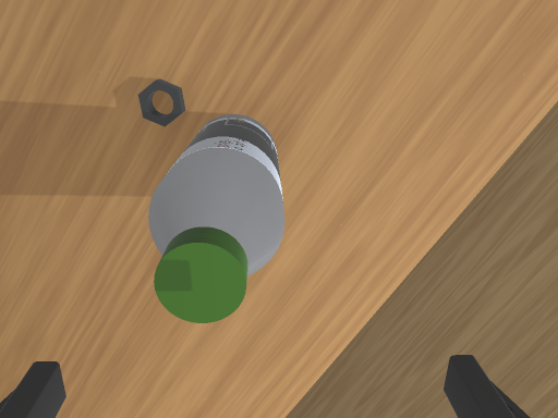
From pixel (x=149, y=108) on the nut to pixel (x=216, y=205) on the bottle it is 15 centimetres.
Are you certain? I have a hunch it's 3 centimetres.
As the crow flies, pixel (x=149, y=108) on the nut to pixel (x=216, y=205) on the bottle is 15 centimetres.
